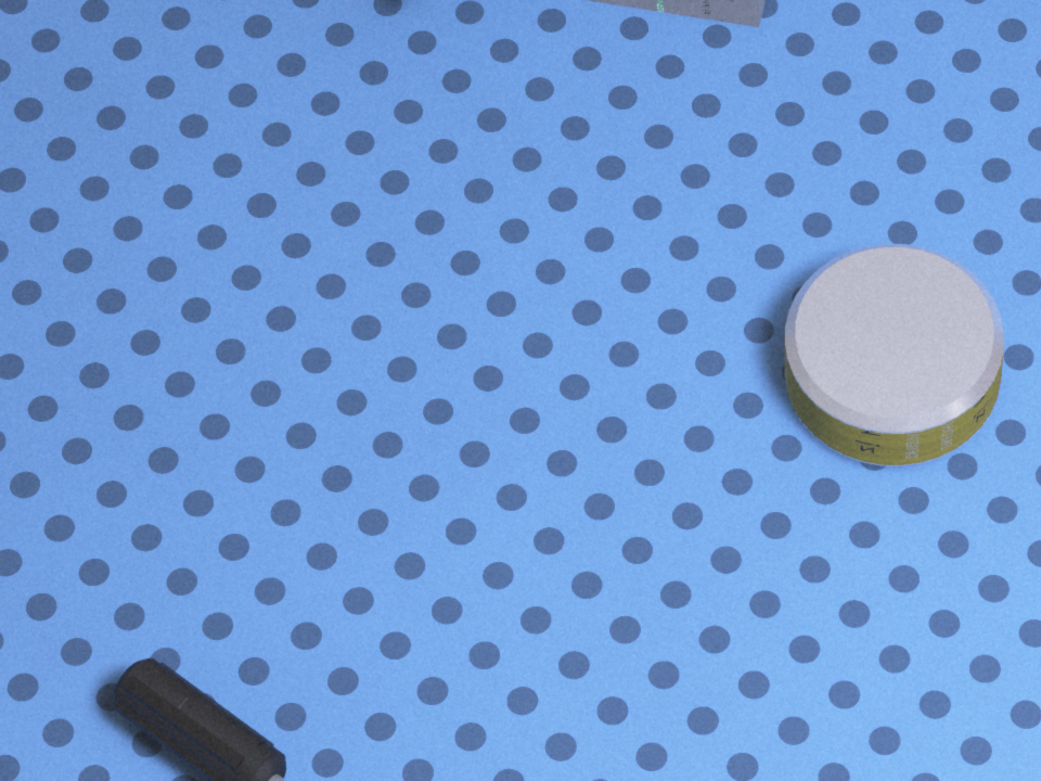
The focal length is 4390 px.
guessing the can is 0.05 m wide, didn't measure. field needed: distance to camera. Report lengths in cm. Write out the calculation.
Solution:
Actual span ≈ 8.4 cm
Edges: (785, 355), (1002, 355)
Span in the image = 1002 - 785 = 217 px
Distance from the camera = focal length × actual span / span in the image = 4390 × 8.4 / 217 = 169.9 cm
